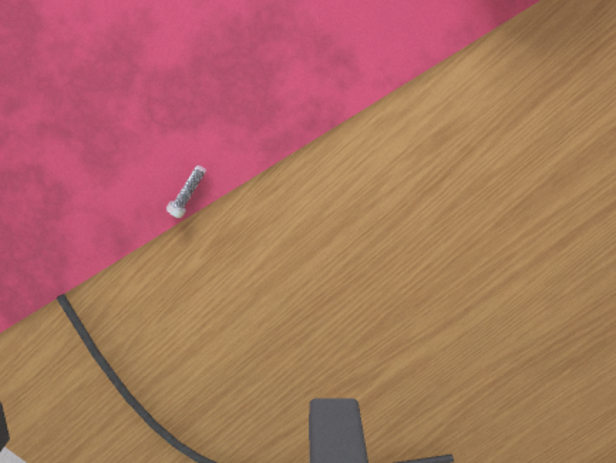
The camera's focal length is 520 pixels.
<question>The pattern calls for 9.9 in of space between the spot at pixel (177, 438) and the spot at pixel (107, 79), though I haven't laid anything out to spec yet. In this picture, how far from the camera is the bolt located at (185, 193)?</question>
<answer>13.7 in.</answer>
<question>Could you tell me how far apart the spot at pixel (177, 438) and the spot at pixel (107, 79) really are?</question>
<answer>11.3 in.</answer>
